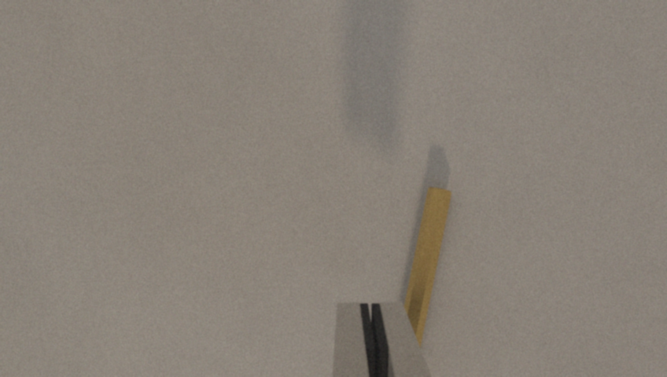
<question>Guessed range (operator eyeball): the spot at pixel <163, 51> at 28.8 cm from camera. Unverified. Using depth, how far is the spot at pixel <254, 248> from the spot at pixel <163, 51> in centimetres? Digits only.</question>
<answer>7.6</answer>
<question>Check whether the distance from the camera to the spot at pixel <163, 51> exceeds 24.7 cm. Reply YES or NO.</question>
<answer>NO</answer>
